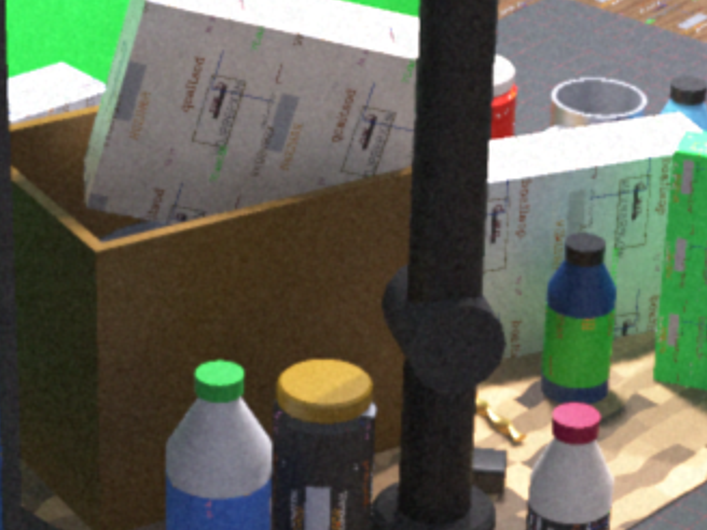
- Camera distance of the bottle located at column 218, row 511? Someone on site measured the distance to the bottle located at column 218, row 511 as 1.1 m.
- 1.1 m
